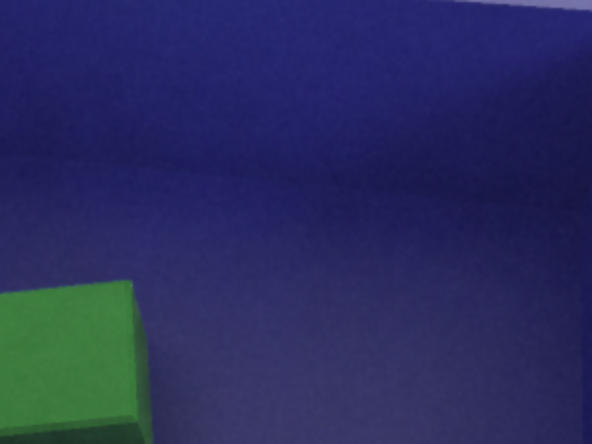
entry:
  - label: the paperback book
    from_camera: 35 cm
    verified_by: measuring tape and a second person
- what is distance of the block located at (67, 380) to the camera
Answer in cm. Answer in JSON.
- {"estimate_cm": 20.5}
